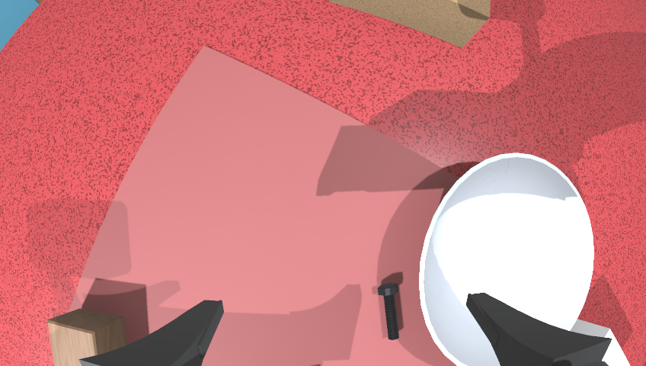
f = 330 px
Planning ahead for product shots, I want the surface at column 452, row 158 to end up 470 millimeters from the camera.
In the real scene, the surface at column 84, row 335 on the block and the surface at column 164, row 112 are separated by 168 millimeters, point to point.
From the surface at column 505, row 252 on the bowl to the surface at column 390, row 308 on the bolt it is 100 millimeters.
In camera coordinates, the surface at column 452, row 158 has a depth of 234 millimeters.
